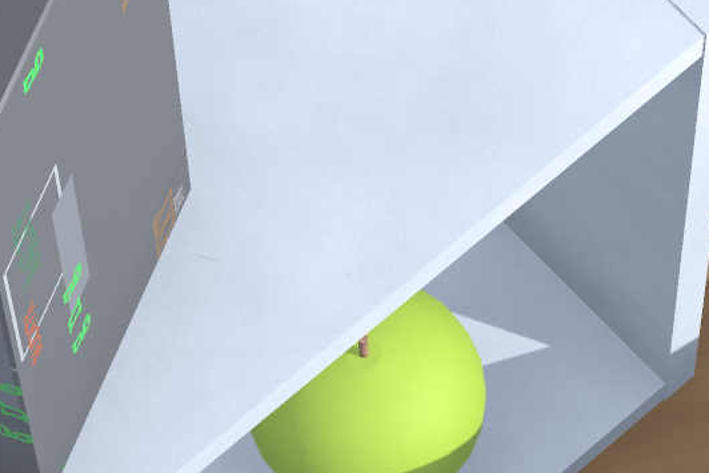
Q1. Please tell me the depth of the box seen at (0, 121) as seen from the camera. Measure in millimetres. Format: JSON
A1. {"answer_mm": 906}

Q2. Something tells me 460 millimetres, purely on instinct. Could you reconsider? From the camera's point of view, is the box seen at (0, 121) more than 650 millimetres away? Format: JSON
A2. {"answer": true}

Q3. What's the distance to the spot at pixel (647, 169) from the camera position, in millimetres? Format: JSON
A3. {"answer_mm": 1205}

